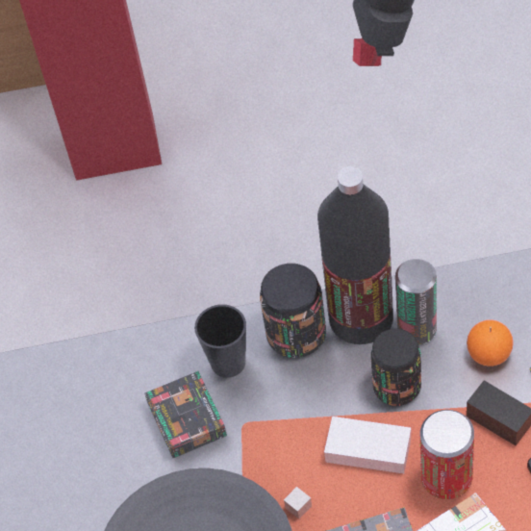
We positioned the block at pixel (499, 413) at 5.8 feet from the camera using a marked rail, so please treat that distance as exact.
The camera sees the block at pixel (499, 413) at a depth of 5.8 feet.
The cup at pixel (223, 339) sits 6 feet from the camera.
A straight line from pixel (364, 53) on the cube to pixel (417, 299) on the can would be 0.9 feet long.
